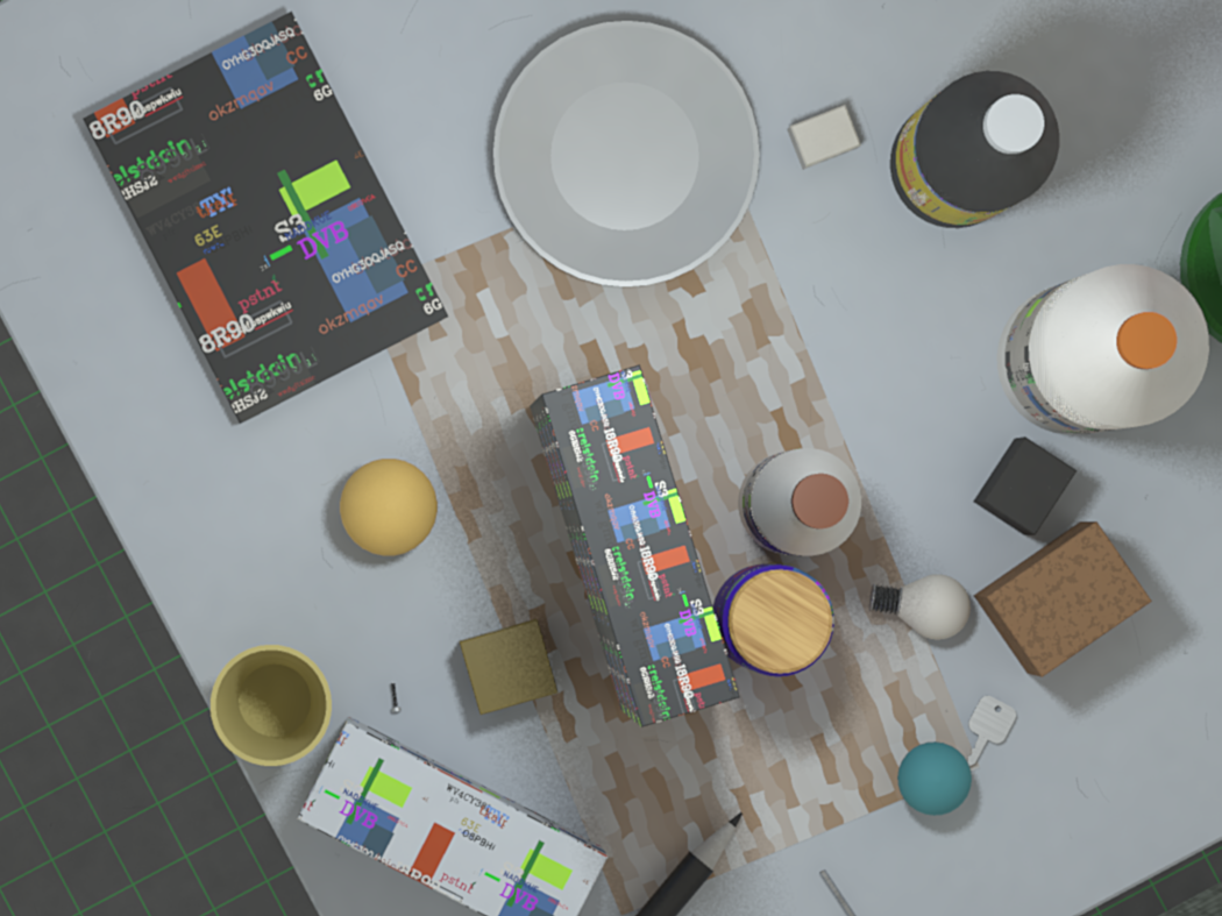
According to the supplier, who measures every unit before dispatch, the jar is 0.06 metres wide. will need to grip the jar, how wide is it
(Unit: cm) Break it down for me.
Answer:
Actual size = 6.0 cm (given)
So the width is 6.0 cm.
